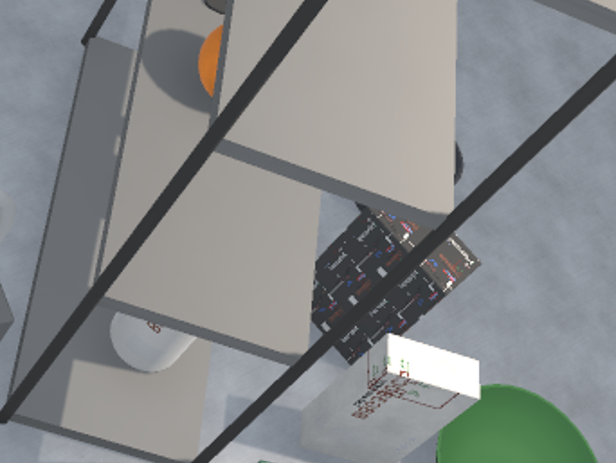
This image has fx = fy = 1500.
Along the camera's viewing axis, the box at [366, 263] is 134.3cm out.
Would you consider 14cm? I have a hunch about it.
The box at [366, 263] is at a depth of 134.3cm.
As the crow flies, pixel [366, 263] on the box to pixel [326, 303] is 7.8cm.
